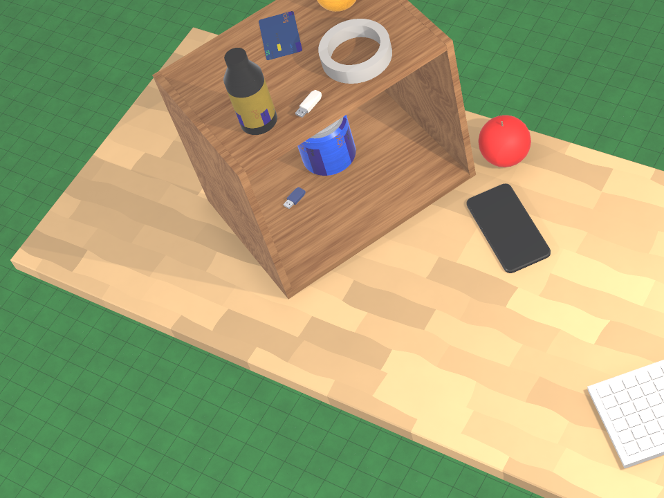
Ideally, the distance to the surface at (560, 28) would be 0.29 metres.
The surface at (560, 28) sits 3.49 metres from the camera.
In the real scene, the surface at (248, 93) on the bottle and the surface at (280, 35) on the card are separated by 0.2 metres, point to point.
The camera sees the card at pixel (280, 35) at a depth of 1.97 metres.
